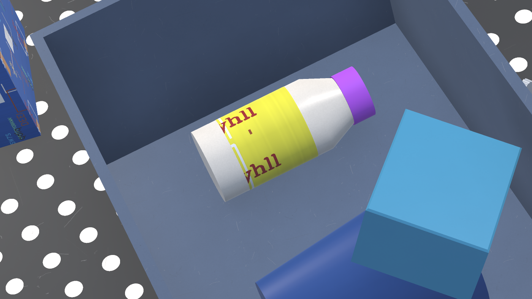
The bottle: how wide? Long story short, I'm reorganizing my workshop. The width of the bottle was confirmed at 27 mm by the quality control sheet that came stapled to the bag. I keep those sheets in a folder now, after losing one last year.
27 mm

